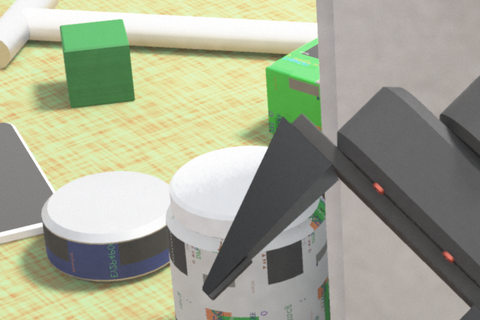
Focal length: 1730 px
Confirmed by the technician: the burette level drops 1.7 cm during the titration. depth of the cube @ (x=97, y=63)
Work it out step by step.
True size ≈ 4.7 cm
Opposite edges: (65, 67), (130, 59)
Apparent size = √((130 − 65)² + (67 − 59)²) = 65 px
Distance = focal length × true size / apparent size = 1730 × 4.7 / 65 = 125.1 cm
